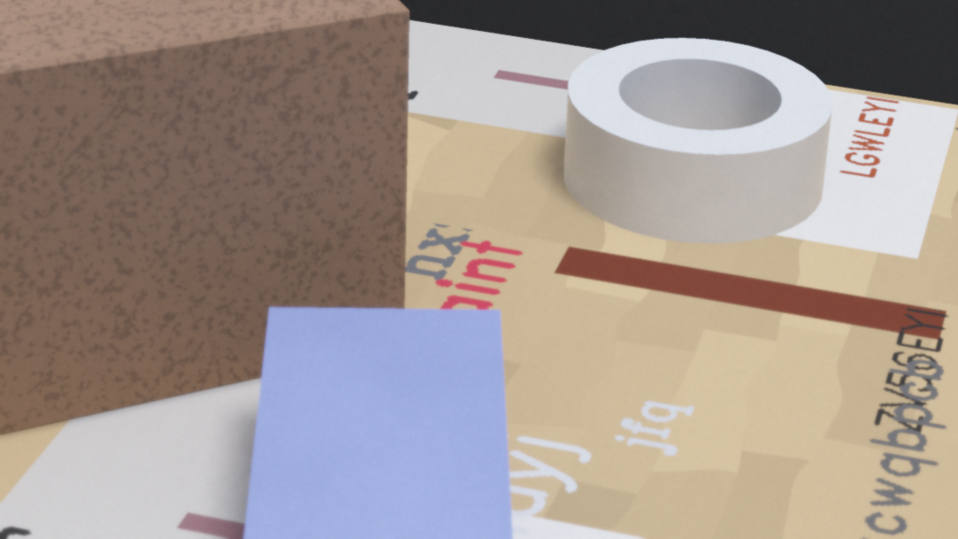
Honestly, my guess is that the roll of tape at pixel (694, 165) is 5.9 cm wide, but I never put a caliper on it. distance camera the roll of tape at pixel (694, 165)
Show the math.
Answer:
Actual span ≈ 5.0 cm
Opposite edges: (566, 133), (827, 148)
Apparent span = √((827 − 566)² + (148 − 133)²) = 261 px
Focal length ≈ 2380 px
Depth = focal length × actual span / apparent span = 2380 × 5.0 / 261 = 45.6 cm
